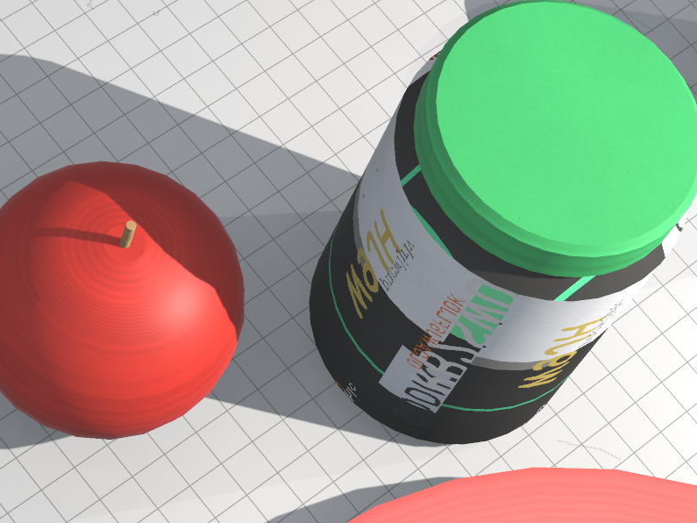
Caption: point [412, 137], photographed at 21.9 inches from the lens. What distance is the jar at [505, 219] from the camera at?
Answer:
21 inches
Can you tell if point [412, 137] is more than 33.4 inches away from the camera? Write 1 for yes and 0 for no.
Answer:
0
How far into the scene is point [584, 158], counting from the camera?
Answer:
21.5 inches
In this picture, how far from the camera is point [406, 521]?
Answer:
23.8 inches
